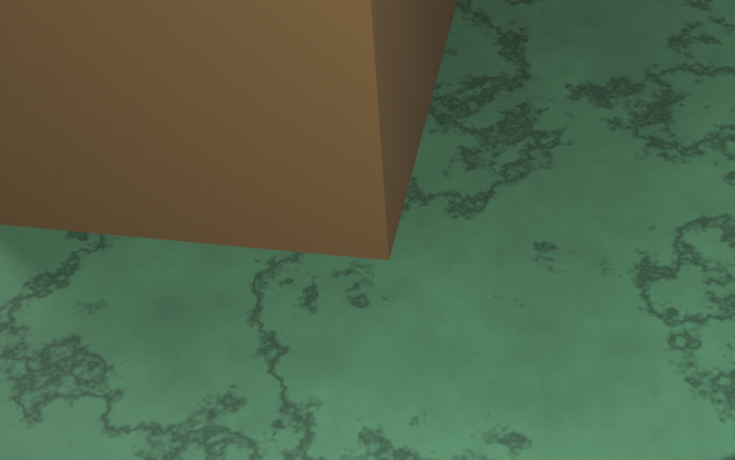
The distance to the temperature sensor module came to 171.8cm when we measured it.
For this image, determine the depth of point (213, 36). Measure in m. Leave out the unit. 0.746
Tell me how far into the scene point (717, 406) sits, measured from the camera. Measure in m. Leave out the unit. 0.737
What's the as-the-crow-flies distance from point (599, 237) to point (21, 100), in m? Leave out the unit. 0.392
